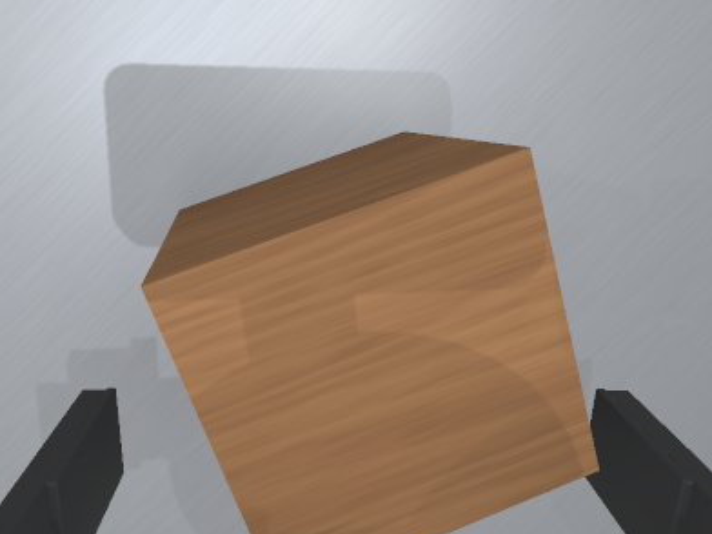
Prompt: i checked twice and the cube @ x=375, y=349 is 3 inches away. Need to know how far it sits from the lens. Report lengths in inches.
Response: 3 inches

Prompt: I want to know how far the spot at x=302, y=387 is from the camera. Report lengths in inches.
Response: Approximately 3 inches

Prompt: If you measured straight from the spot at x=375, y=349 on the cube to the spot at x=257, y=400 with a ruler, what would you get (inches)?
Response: Approximately 0.7 inches

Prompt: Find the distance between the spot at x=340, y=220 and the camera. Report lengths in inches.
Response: Approximately 2.7 inches

